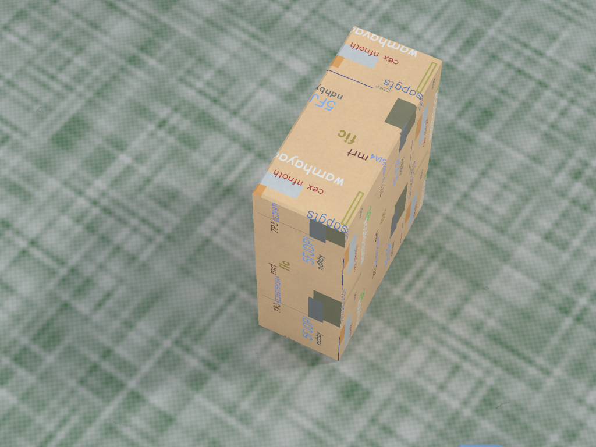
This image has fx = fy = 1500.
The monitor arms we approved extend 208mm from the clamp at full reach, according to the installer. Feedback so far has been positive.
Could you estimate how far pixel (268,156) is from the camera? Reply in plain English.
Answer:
Its depth is about 557mm.
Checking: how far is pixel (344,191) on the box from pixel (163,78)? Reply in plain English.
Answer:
About 153mm apart.
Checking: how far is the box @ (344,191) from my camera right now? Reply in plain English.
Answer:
445mm or so.
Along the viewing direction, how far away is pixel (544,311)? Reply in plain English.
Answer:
524mm.
